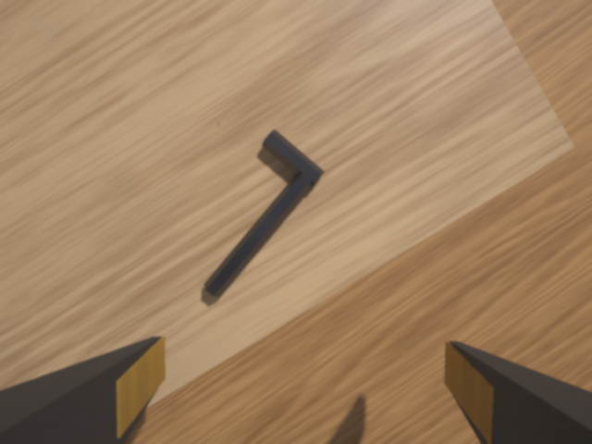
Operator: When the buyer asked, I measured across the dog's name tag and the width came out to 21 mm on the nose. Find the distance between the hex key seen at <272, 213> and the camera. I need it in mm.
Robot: 169
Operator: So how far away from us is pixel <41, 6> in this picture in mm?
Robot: 170
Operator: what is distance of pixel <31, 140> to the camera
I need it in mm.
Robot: 174
